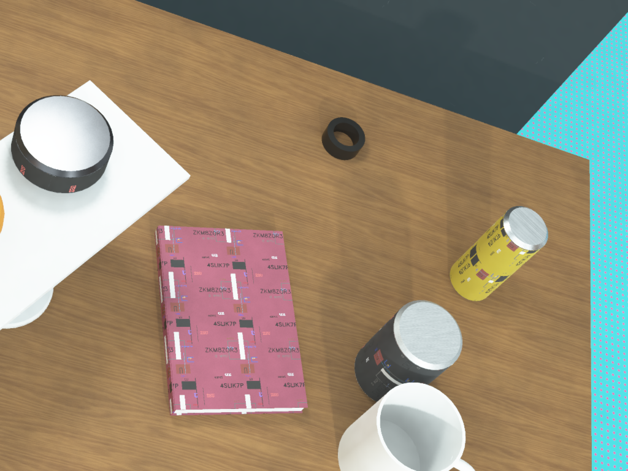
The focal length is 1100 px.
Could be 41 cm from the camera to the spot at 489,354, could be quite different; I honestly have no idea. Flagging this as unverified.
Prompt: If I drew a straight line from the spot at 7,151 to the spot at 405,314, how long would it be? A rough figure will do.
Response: 40 cm

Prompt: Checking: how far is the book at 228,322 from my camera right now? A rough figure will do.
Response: 111 cm

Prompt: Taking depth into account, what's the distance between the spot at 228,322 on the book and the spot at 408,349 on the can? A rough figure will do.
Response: 19 cm

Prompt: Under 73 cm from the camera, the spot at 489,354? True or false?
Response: false

